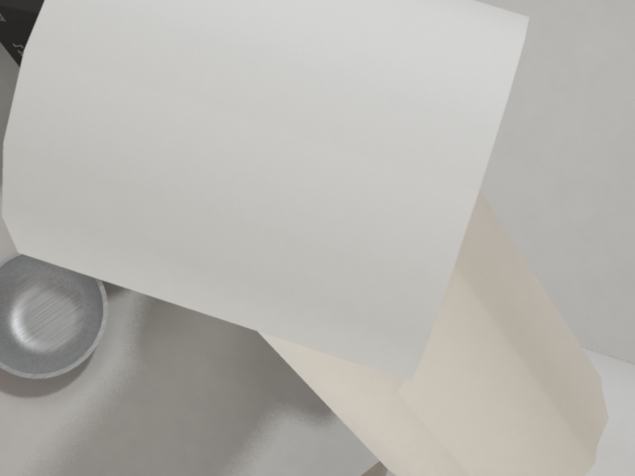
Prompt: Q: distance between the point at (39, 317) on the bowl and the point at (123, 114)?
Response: 20.5 inches

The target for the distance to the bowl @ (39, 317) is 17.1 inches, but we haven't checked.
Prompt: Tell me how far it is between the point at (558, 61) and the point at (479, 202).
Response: 19.2 inches

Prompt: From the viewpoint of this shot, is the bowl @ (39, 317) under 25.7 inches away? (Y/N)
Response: N

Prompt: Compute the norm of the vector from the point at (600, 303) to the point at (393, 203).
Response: 20.9 inches

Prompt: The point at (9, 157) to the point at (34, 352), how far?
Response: 19.8 inches

